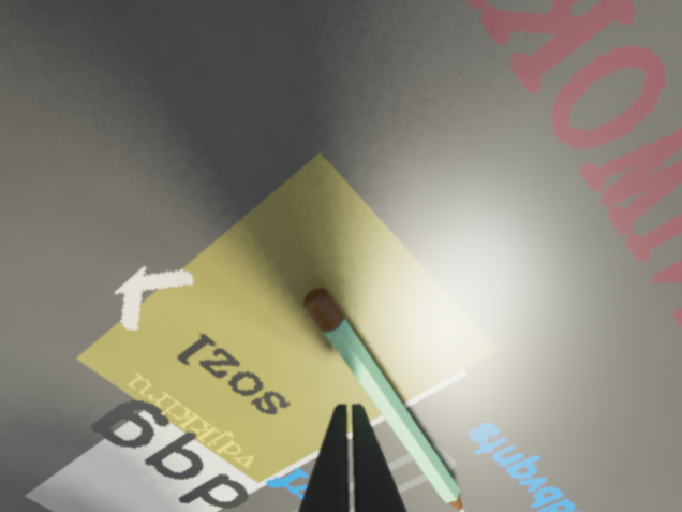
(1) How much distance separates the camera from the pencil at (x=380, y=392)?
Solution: 13.9 cm.
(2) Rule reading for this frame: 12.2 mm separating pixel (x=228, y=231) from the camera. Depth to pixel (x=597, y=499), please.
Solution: 17.2 cm.
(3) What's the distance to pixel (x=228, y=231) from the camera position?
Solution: It looks closer to 12.2 cm, so I'd double-check that 12.2 mm.
